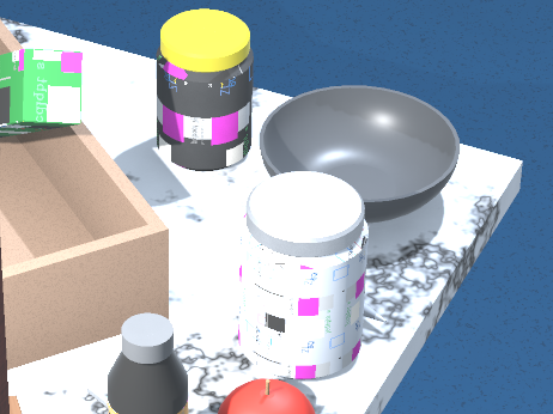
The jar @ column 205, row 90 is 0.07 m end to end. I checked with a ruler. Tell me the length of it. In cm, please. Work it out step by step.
Actual span = 7.0 cm (as stated)
No estimate is needed, so the answer is 7.0 cm.
